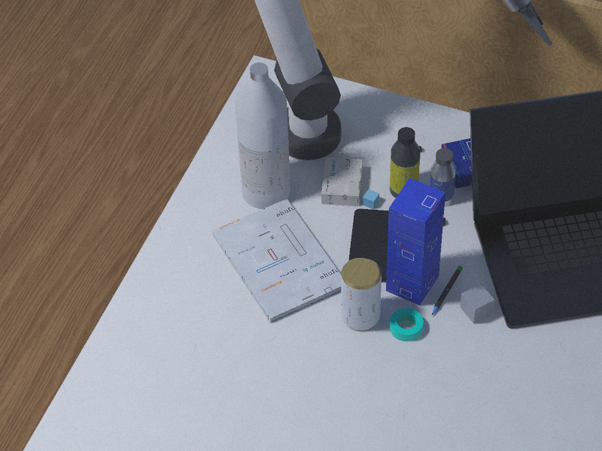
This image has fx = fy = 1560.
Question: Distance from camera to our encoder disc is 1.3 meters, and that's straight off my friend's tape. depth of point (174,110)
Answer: ~4.24 meters

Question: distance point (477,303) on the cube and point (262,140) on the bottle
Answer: ~0.46 meters

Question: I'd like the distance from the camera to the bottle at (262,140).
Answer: ~2.65 meters

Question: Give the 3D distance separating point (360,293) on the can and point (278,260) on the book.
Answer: ~0.22 meters

